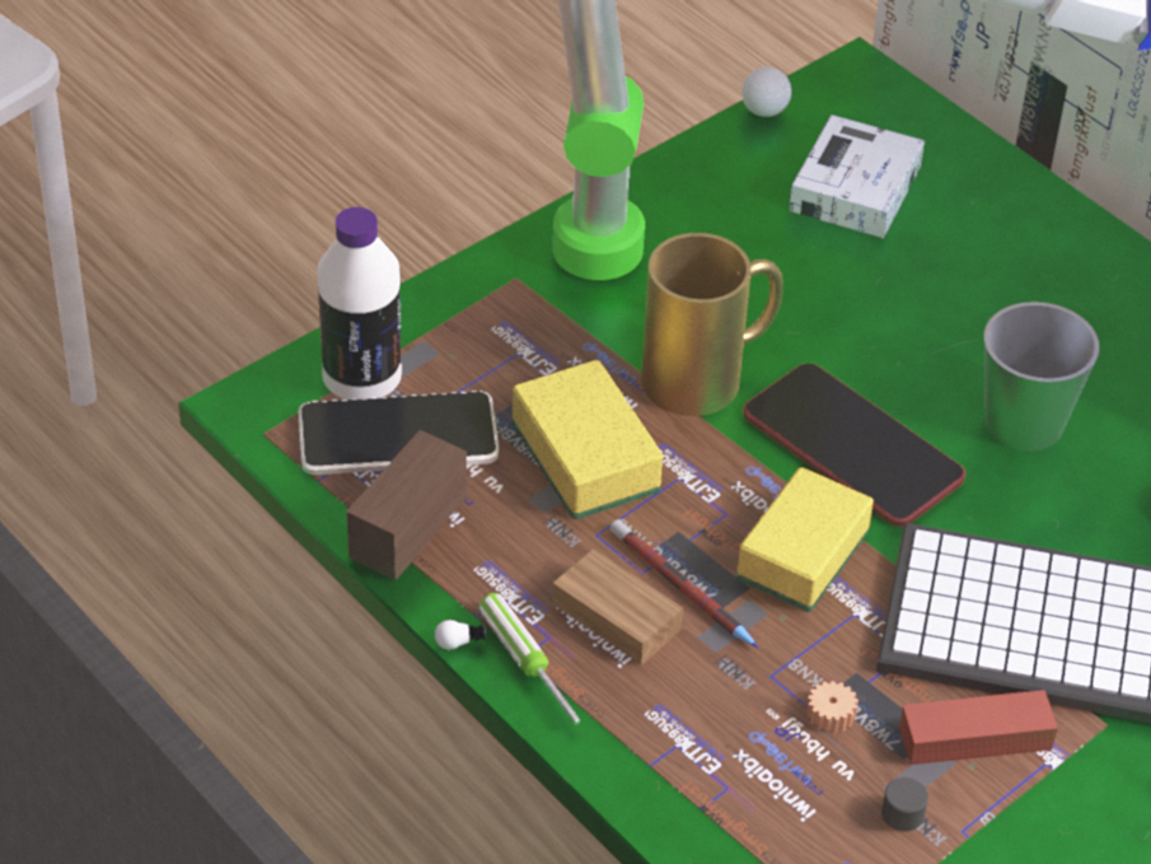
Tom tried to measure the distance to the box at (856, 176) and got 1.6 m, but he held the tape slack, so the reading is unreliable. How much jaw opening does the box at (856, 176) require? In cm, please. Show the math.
Distance from the camera ≈ 222.6 cm
Opposite edges: (806, 161), (907, 190)
Size in the image = √((907 − 806)² + (190 − 161)²) = 105 px
Focal length ≈ 2840 px
Actual size = distance from the camera × size in the image / focal length = 222.6 × 105 / 2840 = 8.2 cm
